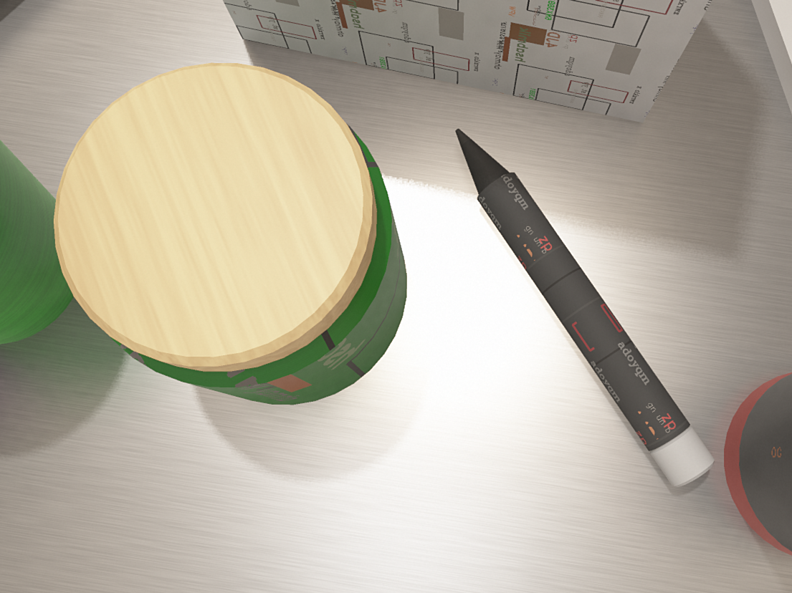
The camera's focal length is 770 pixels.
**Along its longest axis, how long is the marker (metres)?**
around 0.147 m

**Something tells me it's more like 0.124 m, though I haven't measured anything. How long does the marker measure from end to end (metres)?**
around 0.147 m

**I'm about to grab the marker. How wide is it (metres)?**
around 0.016 m

